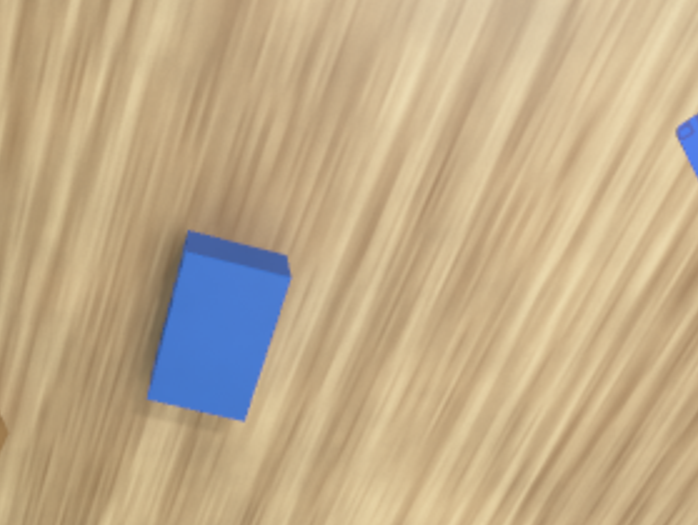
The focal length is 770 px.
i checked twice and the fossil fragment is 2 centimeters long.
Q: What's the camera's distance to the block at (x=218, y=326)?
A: about 30.1 centimeters
